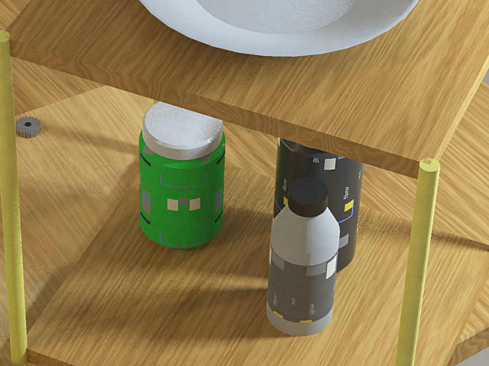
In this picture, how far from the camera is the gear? Roughly 1.75 m.
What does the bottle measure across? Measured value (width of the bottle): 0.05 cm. 0.05 cm can't be right. It looks like about 0.05 m.
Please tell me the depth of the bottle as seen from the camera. Roughly 1.5 m.
